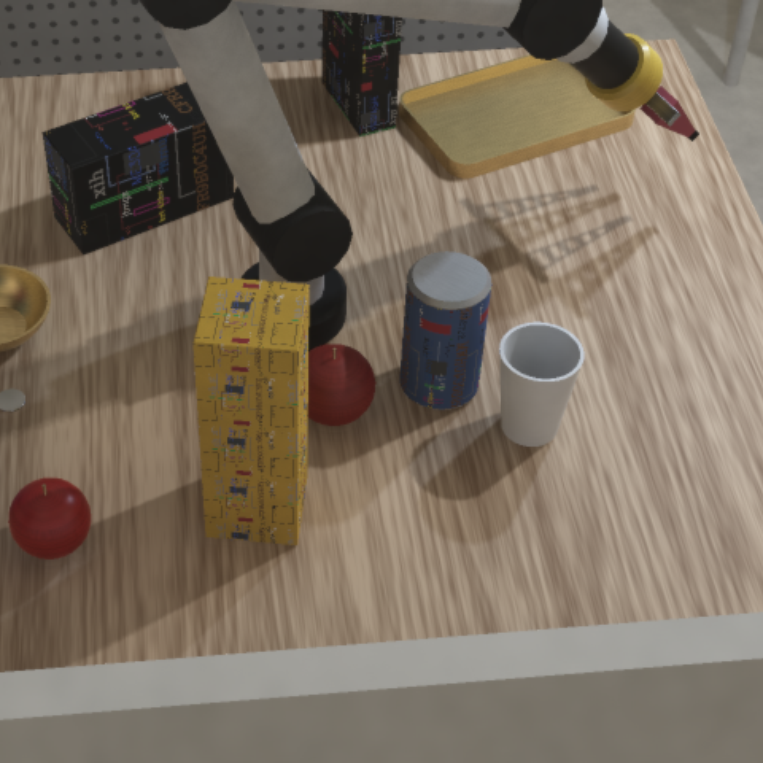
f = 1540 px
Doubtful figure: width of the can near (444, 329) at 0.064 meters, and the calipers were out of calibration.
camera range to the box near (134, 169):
1.372 meters.
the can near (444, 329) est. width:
0.062 meters.
